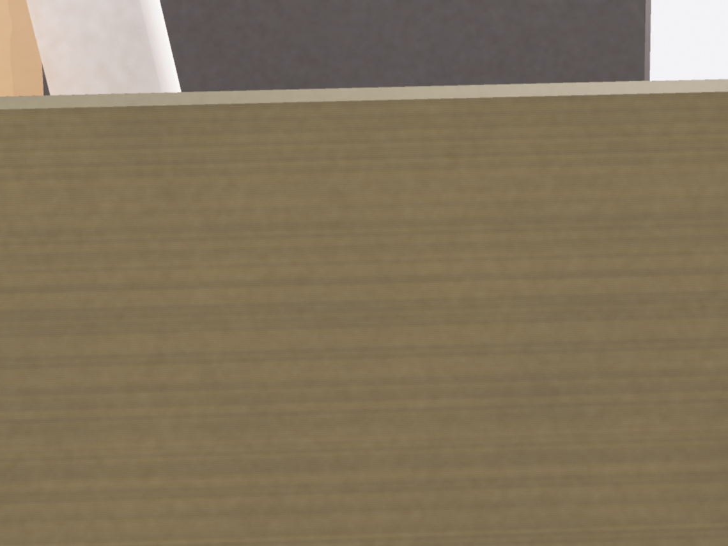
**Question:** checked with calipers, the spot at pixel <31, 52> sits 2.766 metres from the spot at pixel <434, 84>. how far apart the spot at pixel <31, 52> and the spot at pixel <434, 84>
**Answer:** 2.766 metres

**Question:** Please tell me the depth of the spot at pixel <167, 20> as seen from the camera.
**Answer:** roughly 1.492 metres

